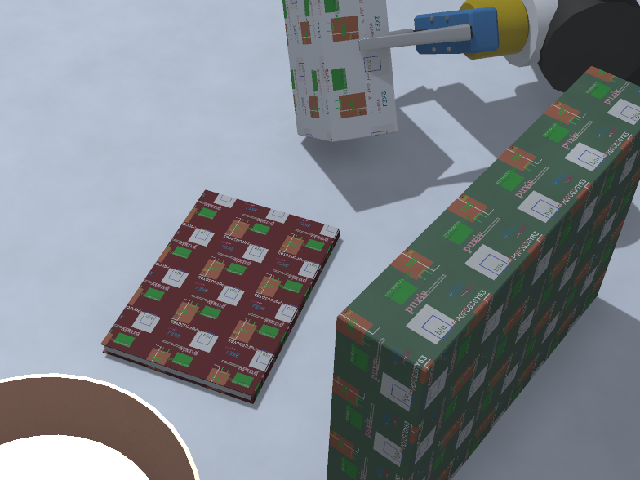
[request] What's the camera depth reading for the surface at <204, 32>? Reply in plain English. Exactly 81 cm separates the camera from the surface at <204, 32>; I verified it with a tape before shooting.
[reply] Relative to the camera, the surface at <204, 32> sits at a depth of 81 cm.
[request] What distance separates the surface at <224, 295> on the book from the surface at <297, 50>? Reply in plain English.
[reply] In the real scene, the surface at <224, 295> on the book and the surface at <297, 50> are separated by 18.9 cm, point to point.
